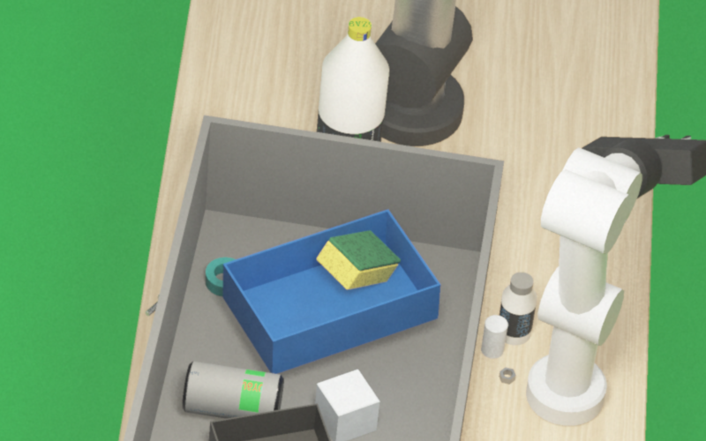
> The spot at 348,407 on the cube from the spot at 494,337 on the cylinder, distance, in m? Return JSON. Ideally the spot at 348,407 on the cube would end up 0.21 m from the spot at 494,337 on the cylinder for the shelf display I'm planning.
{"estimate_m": 0.24}
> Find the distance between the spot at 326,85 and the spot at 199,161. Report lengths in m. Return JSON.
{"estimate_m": 0.2}
